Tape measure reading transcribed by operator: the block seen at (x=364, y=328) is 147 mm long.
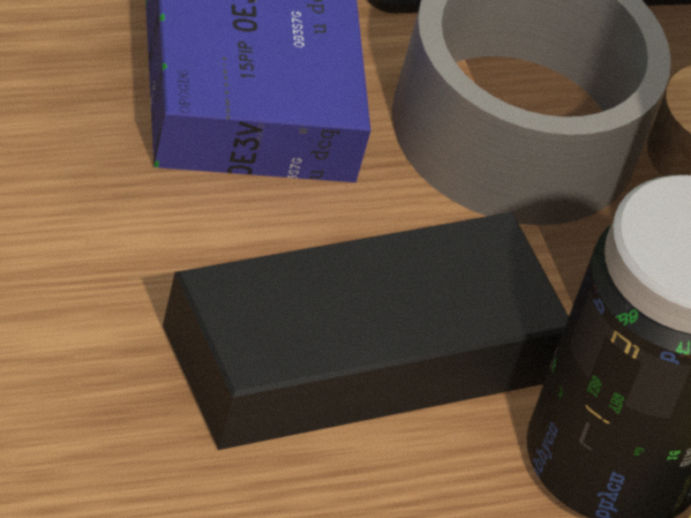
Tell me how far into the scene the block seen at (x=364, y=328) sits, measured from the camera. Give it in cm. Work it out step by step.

Real size = 14.7 cm (your figure)
Opposite edges: (180, 364), (553, 289)
Size in the image = sqrt((553 - 180)**2 + (364 - 289)**2) = 380 px
Focal length ~ 3310 px
Depth = focal length * real size / size in the image = 3310 * 14.7 / 380 = 128.0 cm
